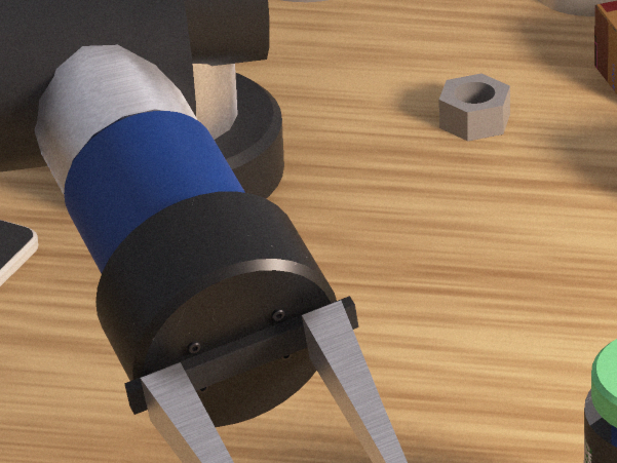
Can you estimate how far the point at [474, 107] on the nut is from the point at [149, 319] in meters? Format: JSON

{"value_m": 0.49}

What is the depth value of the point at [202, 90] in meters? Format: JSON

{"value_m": 1.78}

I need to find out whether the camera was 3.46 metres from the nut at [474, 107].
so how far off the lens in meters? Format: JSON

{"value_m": 1.84}

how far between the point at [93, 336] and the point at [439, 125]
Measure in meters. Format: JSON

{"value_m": 0.23}

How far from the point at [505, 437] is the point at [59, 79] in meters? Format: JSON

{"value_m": 0.29}

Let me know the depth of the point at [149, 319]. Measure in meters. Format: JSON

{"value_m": 1.39}

